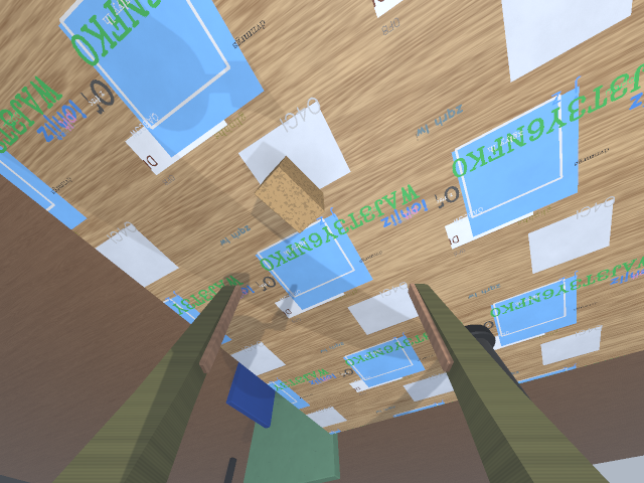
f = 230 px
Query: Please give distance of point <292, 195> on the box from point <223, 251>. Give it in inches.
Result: 7.1 inches
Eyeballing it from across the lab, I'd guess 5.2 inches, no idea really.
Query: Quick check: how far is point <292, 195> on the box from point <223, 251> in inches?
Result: 7.1 inches
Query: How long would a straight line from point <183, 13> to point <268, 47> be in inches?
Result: 3.3 inches
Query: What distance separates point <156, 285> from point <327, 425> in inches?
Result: 24.4 inches
